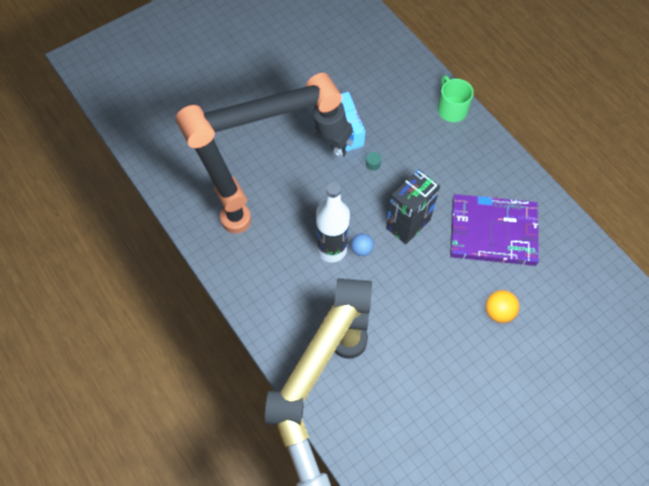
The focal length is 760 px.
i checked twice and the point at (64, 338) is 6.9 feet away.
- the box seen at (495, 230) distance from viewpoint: 5.3 feet
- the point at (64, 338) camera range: 6.9 feet
